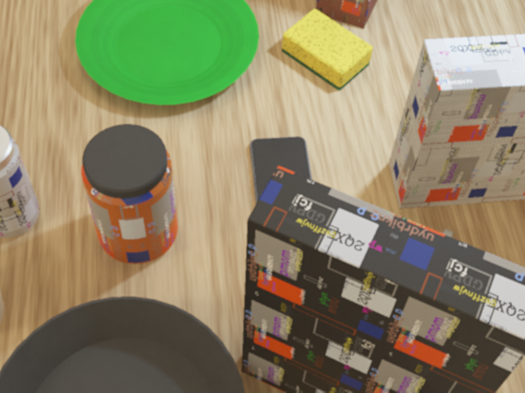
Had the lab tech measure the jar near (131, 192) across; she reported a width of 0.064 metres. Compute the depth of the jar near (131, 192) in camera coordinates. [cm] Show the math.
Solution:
Real span ≈ 6.4 cm, as given
Opposite edges: (87, 198), (173, 189)
Apparent span = √((173 - 87)² + (198 - 189)²) = 86 px
Focal length ≈ 810 px
Depth = focal length · real span / apparent span = 810 · 6.4 / 86 = 60.3 cm
